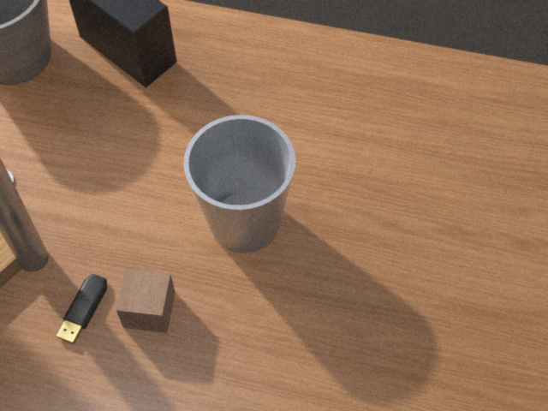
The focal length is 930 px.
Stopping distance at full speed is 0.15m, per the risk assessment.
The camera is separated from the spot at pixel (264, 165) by 0.618m.
